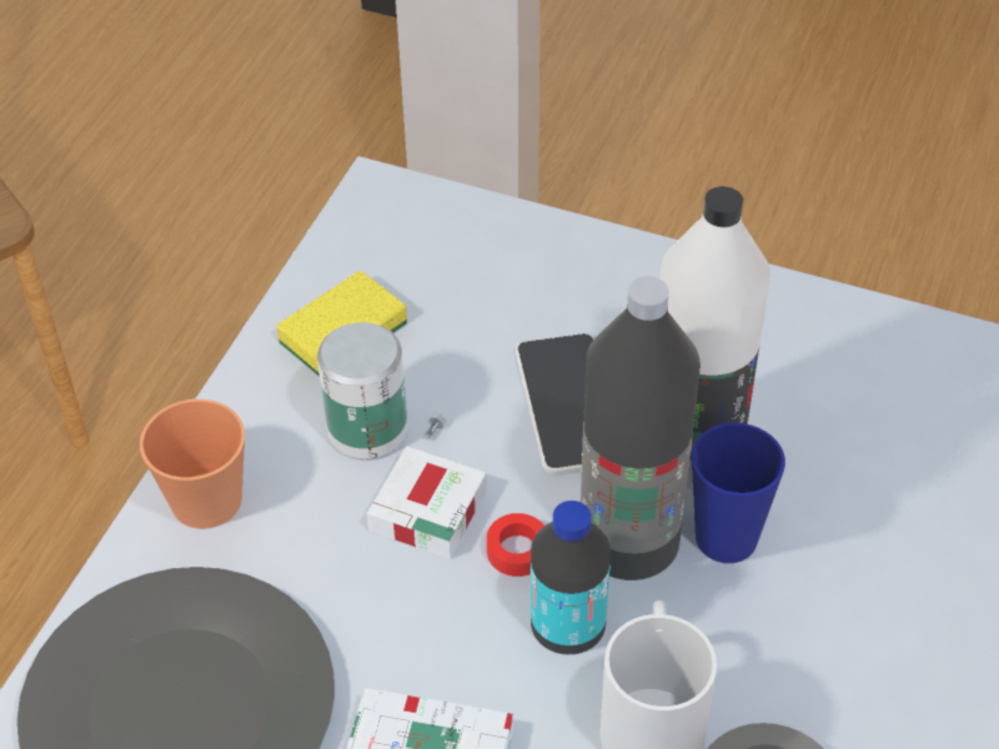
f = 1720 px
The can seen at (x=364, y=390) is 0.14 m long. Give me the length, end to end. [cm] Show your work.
Actual span = 14.0 cm (given)
So the length is 14.0 cm.
